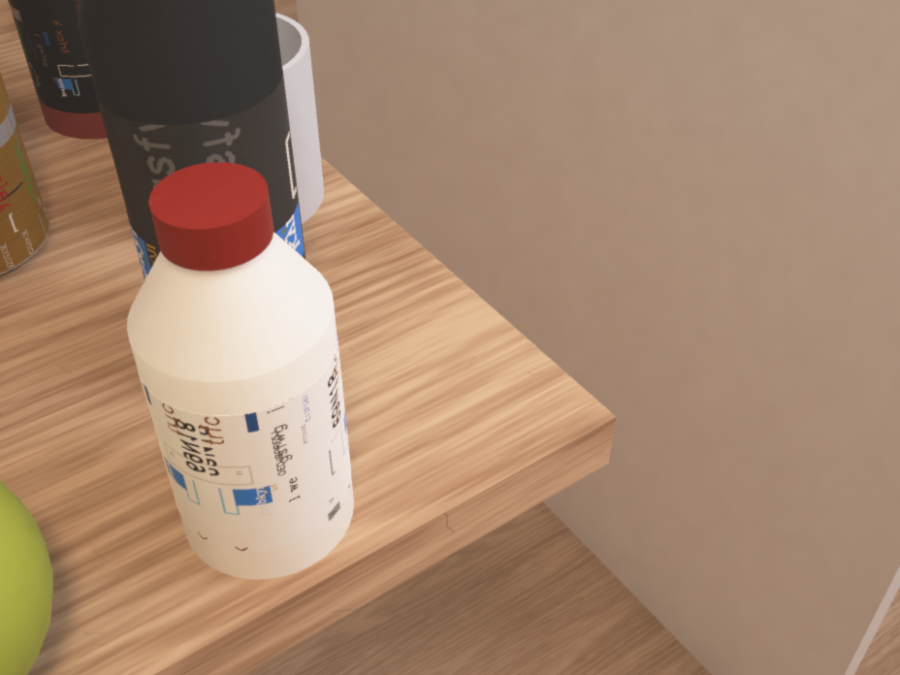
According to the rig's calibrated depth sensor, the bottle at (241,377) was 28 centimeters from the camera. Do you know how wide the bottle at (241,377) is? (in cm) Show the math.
Distance from the camera ≈ 28.0 cm, as given
Endpoints: (145, 396), (337, 343)
Apparent span = √((337 - 145)² + (396 - 343)²) = 199 px
Focal length ≈ 1010 px
Physical span = distance from the camera × apparent span / focal length = 28.0 × 199 / 1010 = 5.5 cm
